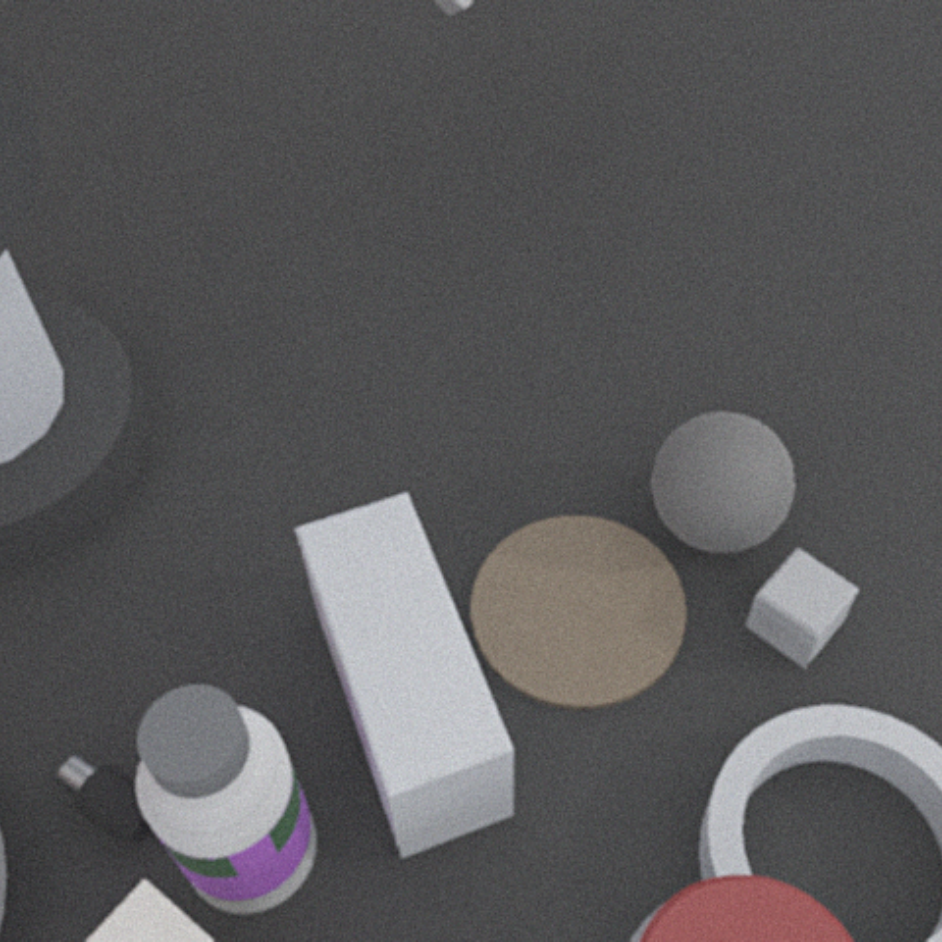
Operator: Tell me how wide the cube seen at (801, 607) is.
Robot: 3 cm
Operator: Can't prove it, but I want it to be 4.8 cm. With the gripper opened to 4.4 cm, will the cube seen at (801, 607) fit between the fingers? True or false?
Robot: True
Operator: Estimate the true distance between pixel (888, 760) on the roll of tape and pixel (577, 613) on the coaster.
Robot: 12.8 cm
